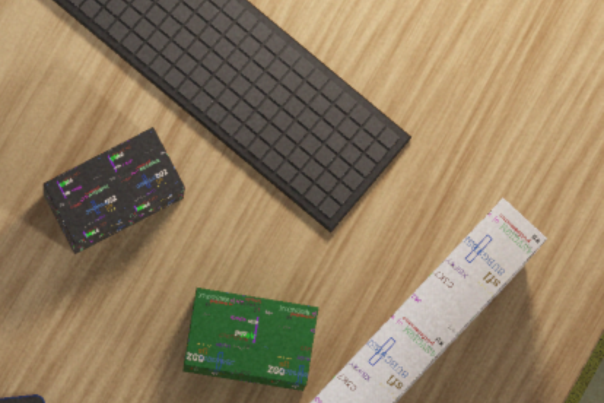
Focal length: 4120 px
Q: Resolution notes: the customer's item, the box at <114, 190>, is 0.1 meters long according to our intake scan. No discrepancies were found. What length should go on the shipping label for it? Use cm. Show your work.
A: Real size = 10.0 cm (from the question)
So the length is 10.0 cm.
